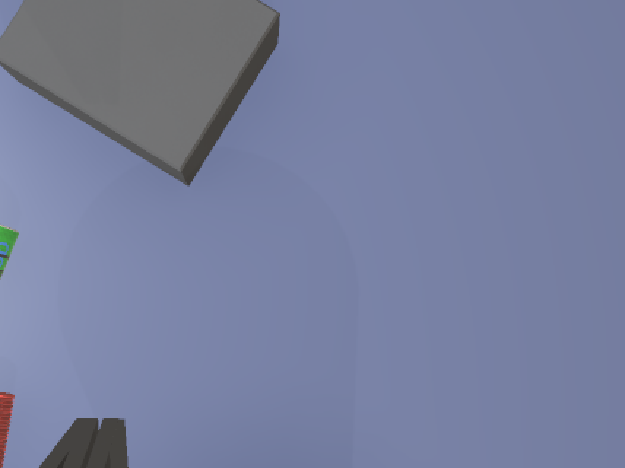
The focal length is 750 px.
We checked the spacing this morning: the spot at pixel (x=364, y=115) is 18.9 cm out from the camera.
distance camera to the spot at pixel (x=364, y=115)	18.9 cm
